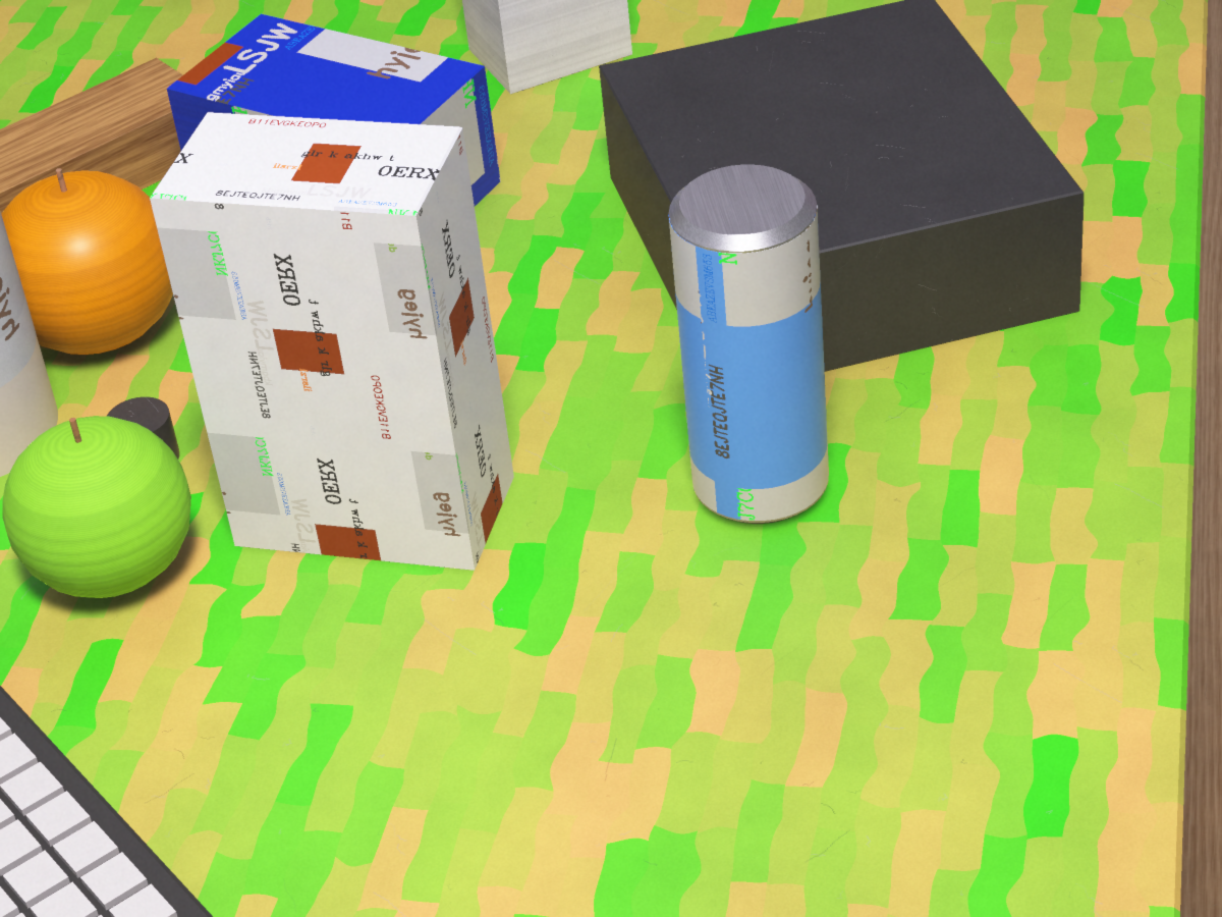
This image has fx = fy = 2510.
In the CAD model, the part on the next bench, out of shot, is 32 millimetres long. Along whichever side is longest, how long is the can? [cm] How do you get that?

Depth ≈ 93.2 cm
Endpoints: (741, 165), (757, 523)
Size in the image = √((757 − 741)² + (523 − 165)²) = 358 px
Real size = depth × size in the image / focal length = 93.2 × 358 / 2510 = 13.3 cm
